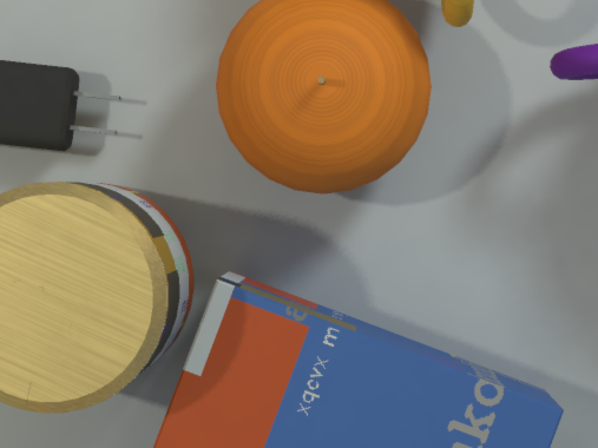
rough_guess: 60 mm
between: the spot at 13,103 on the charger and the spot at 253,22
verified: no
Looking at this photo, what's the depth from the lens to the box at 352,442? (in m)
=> 0.665
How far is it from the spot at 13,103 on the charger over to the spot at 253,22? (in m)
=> 0.098
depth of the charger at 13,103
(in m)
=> 0.713
